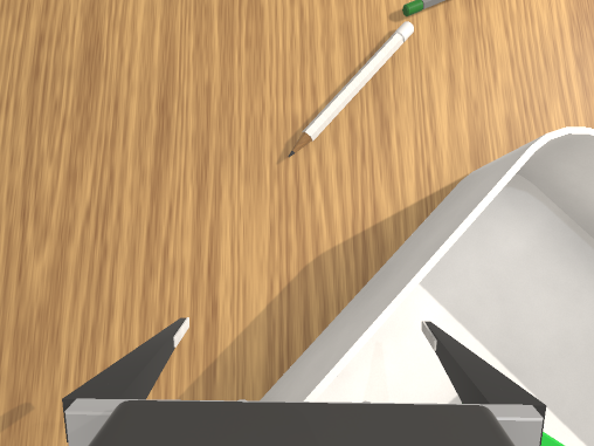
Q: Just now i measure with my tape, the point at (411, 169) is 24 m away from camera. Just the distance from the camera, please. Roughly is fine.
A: That 24 m doesn't fit this picture. I'd estimate 24 cm.
